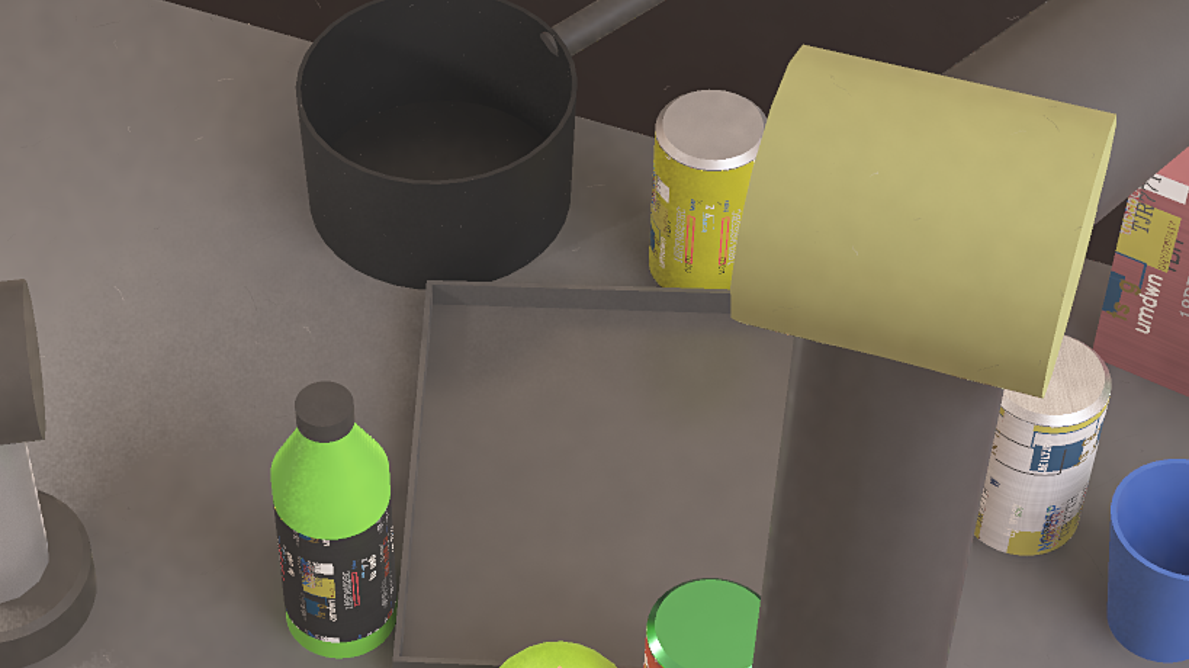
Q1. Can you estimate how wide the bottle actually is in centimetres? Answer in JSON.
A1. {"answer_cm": 6}

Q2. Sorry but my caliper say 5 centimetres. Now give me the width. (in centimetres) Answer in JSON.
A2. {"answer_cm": 5}

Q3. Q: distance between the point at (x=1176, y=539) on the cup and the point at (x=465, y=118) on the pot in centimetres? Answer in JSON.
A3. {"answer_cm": 44}

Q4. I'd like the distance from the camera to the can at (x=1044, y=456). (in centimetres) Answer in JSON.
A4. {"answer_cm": 122}

